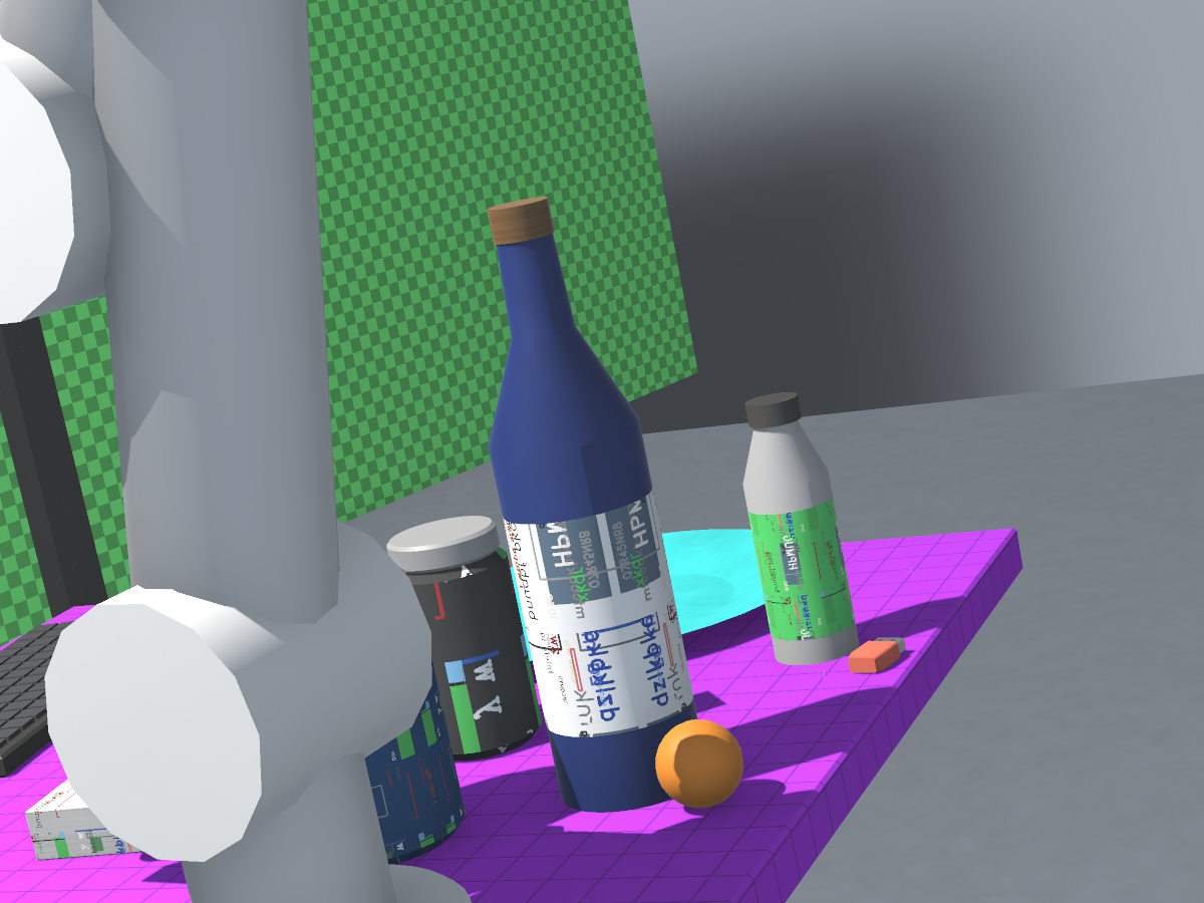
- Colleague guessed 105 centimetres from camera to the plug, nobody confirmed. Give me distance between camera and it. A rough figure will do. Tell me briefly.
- Roughly 129 centimetres from the viewpoint.
